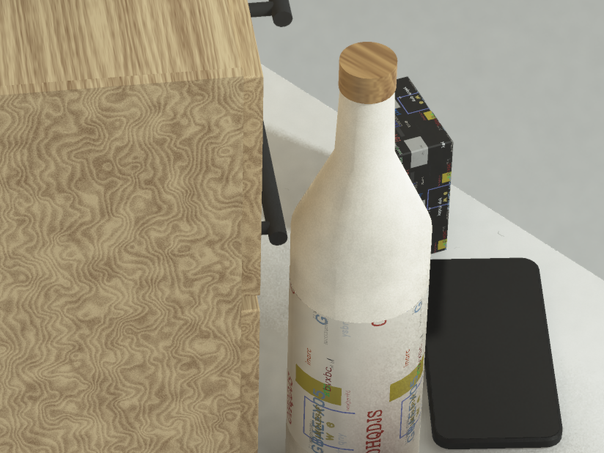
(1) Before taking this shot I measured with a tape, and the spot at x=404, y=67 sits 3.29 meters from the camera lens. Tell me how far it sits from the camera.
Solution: 3.29 meters
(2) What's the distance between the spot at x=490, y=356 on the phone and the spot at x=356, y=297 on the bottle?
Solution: 0.22 meters
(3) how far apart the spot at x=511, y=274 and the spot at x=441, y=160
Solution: 0.08 meters
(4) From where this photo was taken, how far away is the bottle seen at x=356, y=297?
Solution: 1.85 meters
